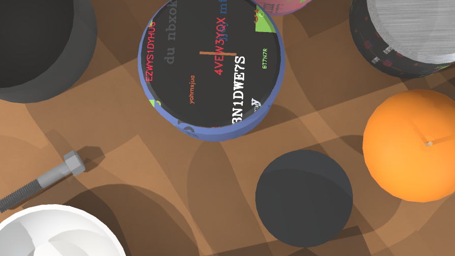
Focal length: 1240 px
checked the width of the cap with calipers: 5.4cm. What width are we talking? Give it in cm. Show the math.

Actual size = 5.4 cm (as stated)
No estimate is needed, so the answer is 5.4 cm.
